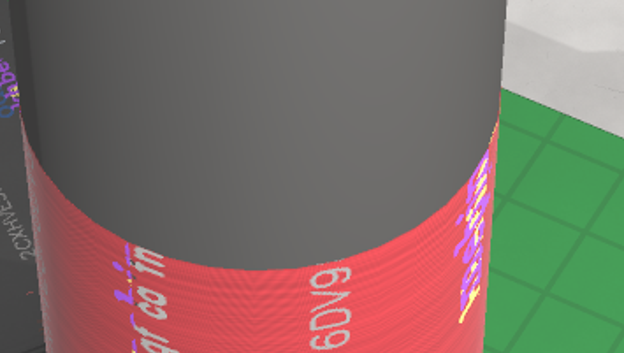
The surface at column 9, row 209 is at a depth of 72 cm.
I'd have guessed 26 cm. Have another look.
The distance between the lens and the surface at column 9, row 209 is 72 cm.
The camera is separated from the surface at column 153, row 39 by 50.7 cm.
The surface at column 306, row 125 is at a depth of 52 cm.
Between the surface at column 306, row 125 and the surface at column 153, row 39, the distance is 3.1 cm.
